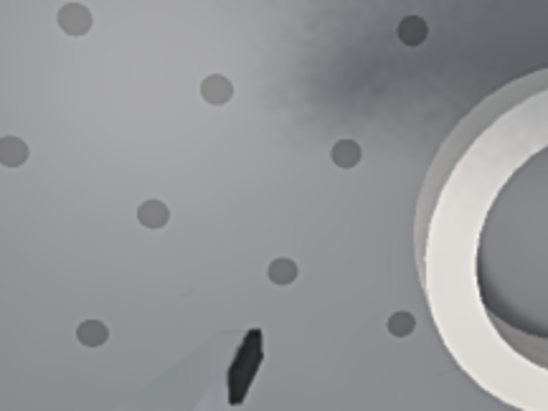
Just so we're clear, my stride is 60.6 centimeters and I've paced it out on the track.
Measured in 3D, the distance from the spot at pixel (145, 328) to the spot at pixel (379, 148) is 8.6 centimeters.
